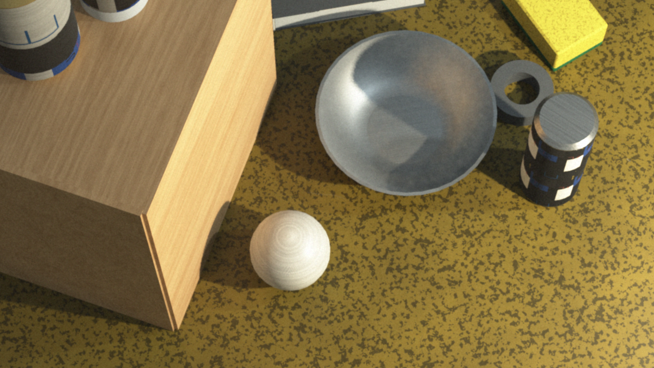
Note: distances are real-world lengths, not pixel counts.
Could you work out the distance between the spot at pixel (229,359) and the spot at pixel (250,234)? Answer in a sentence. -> From the spot at pixel (229,359) to the spot at pixel (250,234) it is 11 centimetres.
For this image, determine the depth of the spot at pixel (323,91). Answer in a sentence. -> The camera sees the spot at pixel (323,91) at a depth of 154 centimetres.
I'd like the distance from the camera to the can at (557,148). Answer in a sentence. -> The range from the camera to the can at (557,148) is 142 centimetres.
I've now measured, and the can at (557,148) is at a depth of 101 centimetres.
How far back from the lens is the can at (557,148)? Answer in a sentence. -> Measured from the camera, the can at (557,148) is 101 centimetres away.
